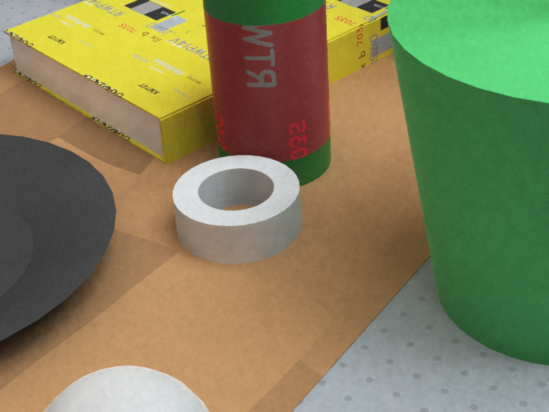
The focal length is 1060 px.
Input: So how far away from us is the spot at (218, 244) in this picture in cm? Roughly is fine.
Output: 43cm
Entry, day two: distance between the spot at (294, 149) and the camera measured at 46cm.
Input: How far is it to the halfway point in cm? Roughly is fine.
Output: 23cm
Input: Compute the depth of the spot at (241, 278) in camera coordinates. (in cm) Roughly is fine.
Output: 42cm
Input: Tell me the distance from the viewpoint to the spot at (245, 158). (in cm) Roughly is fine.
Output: 46cm
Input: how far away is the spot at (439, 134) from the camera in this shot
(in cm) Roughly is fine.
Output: 33cm
